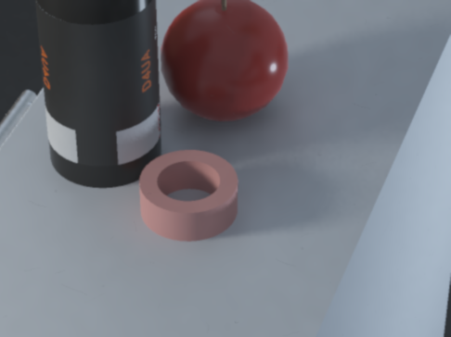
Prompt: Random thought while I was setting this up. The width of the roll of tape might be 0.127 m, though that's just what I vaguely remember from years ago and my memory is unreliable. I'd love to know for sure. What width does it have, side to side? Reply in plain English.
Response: Measured across, the roll of tape comes to 0.049 m.

